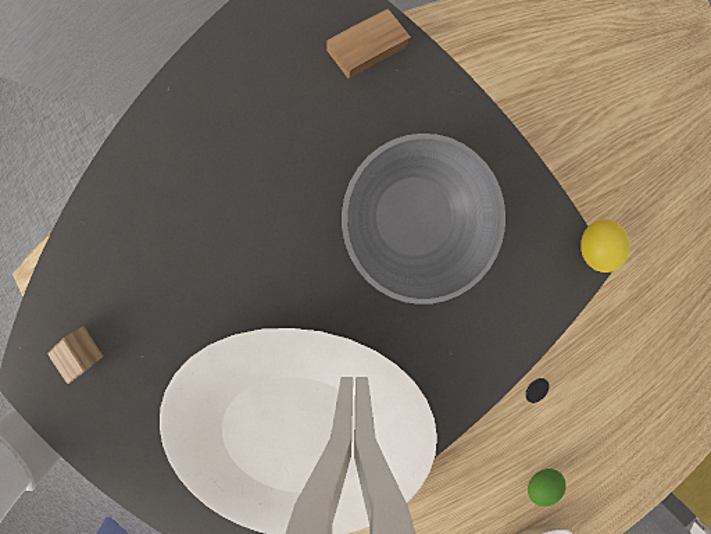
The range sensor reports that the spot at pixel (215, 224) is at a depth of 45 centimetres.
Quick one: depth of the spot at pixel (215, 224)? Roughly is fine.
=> It's 45 centimetres away.
